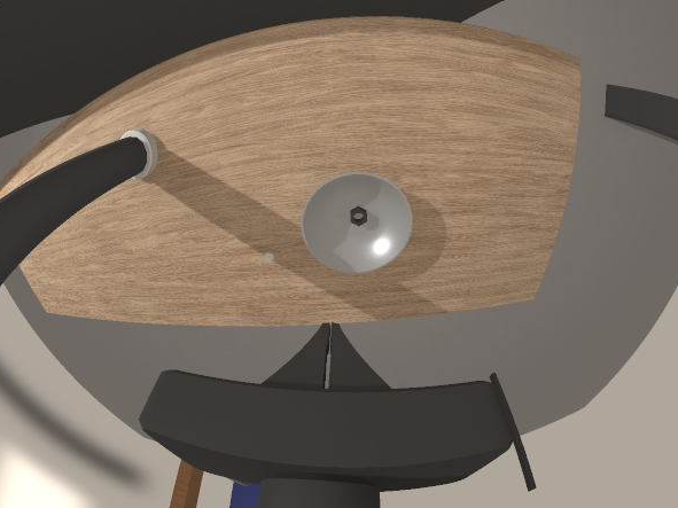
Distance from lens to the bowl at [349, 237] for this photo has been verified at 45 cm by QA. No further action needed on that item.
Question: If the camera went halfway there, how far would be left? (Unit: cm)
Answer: 22.5 cm

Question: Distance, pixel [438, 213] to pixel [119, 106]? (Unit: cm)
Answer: 60.5 cm

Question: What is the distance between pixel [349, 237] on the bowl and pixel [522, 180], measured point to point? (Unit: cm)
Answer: 33.5 cm

